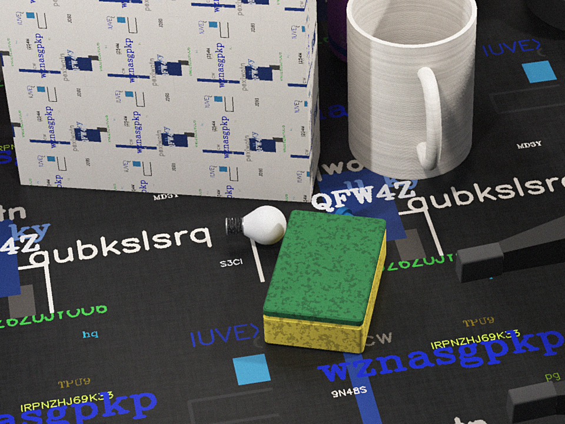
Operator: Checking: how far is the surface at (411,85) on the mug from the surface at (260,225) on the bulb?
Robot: about 13.8 centimeters
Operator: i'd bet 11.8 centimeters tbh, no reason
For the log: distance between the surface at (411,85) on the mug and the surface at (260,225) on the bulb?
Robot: about 13.8 centimeters
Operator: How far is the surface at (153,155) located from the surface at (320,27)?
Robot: about 22.7 centimeters
